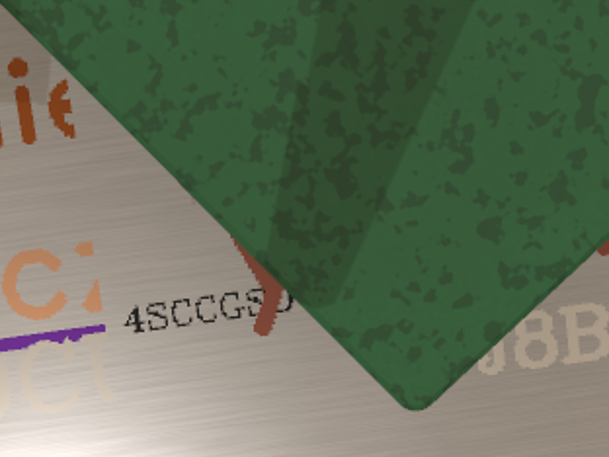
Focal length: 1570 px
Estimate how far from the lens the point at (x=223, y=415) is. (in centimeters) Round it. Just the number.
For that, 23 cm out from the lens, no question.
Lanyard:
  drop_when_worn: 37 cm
23

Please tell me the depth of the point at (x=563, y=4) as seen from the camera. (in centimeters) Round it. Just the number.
19

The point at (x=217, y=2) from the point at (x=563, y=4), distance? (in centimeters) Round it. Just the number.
4

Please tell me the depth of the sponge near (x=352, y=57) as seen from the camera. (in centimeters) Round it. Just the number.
19

